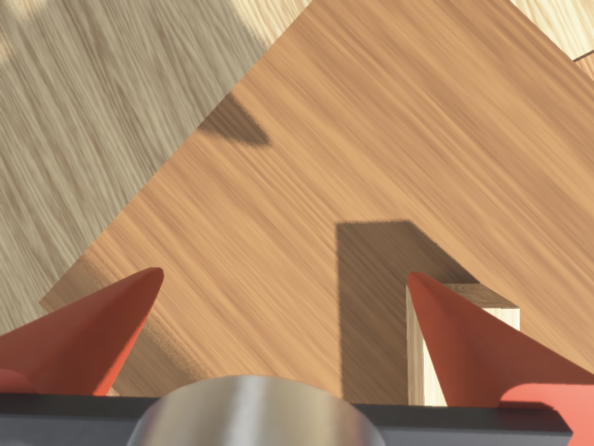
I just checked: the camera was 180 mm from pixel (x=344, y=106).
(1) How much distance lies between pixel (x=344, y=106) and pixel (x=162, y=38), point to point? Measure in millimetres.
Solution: As the crow flies, pixel (x=344, y=106) to pixel (x=162, y=38) is 853 mm.
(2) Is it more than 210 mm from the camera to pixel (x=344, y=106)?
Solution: no
